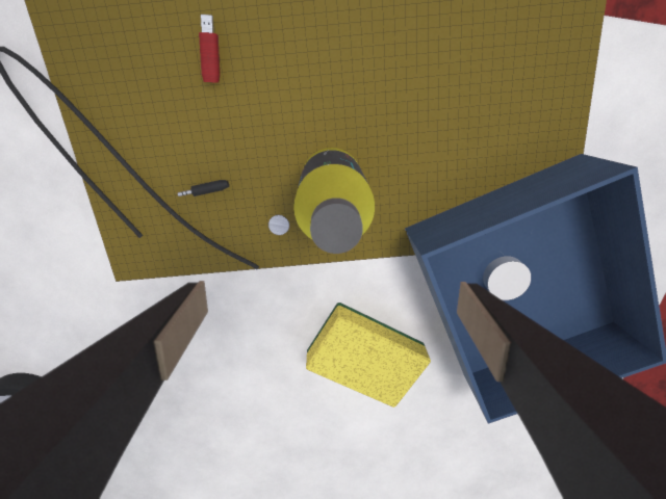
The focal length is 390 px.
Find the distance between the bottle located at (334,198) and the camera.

I'd say 23 centimetres.

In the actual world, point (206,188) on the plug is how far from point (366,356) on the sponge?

It comes to 22.1 centimetres.

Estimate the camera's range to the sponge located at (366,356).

Approximately 39.2 centimetres.

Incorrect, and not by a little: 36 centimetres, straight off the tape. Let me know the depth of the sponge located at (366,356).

36 centimetres.

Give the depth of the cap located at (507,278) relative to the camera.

34.7 centimetres.

